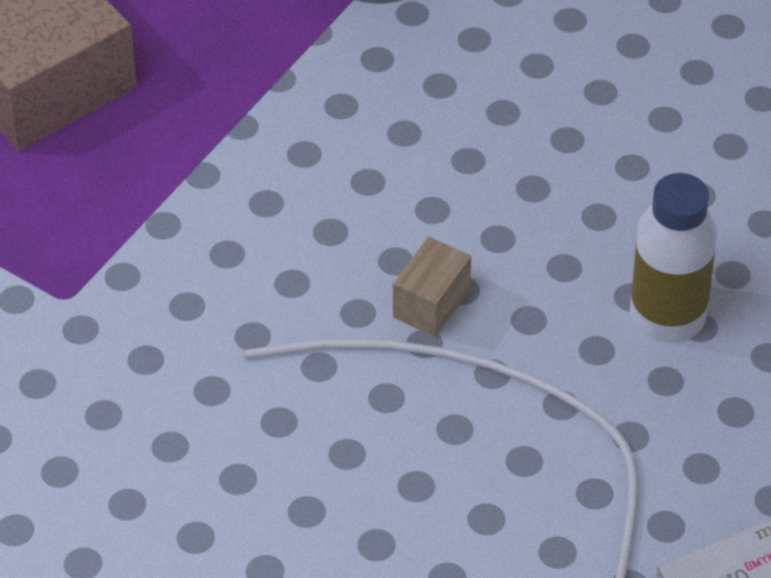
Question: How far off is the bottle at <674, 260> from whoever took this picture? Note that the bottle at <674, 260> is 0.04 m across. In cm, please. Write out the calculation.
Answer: Actual size = 4.0 cm (as stated)
Endpoints: (634, 253), (713, 261)
Apparent size = sqrt((713 - 634)**2 + (261 - 253)**2) = 79 px
Focal length ~ 3110 px
Depth = focal length * actual size / apparent size = 3110 * 4.0 / 79 = 157.5 cm
